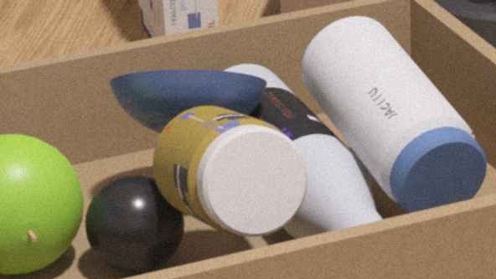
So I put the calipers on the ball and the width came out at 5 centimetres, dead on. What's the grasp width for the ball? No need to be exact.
5 centimetres
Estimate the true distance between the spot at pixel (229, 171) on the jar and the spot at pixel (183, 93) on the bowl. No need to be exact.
12 centimetres
